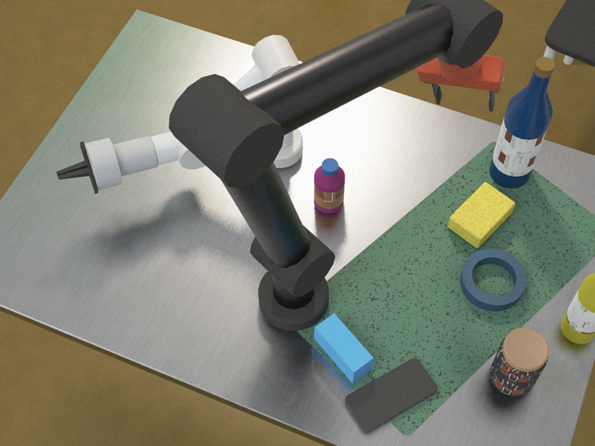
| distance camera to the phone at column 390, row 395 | 57.8 in |
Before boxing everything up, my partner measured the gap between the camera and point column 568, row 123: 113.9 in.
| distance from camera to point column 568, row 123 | 113.9 in |
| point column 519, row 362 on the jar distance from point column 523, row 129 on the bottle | 15.9 in |
